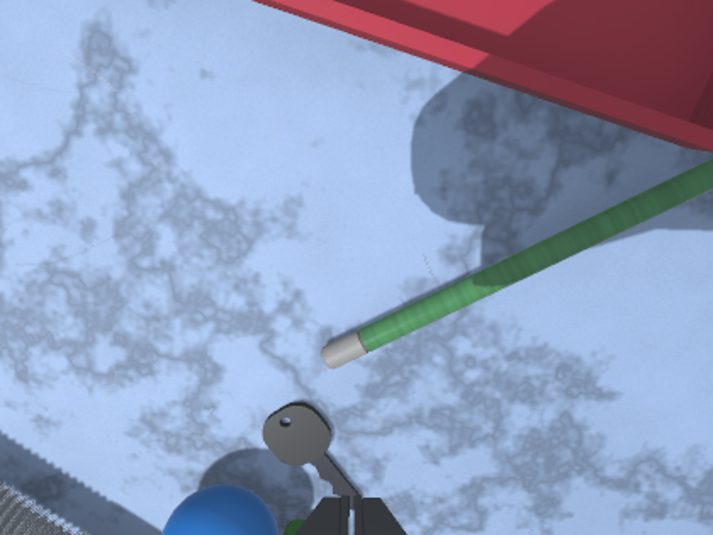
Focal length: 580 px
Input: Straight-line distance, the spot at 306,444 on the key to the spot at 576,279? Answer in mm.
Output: 106 mm.
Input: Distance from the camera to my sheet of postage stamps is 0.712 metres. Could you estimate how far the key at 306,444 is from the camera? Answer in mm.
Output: 202 mm.
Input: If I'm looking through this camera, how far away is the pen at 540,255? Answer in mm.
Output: 175 mm.
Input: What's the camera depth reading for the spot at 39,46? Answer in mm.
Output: 170 mm.
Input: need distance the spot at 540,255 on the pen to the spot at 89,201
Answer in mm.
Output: 142 mm.
